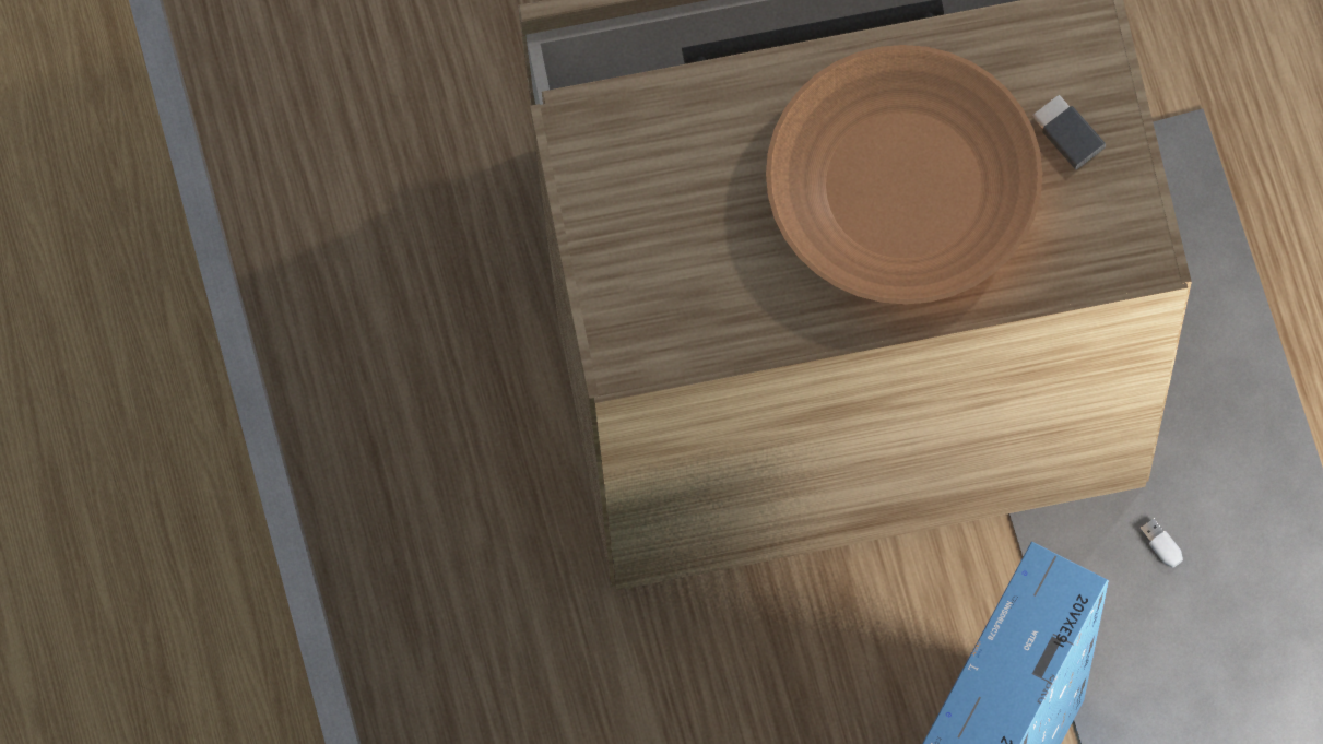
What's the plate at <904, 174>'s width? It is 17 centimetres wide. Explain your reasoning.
Real size = 17.0 cm (as stated)
There's nothing to calculate: the width is 17.0 cm.
